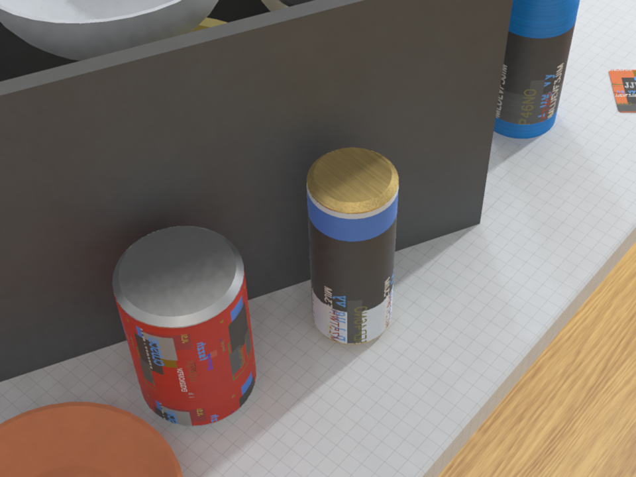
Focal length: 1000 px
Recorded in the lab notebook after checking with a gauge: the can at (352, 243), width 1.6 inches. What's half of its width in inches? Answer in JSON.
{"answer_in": 0.8}
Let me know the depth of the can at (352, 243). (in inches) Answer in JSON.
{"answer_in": 18}
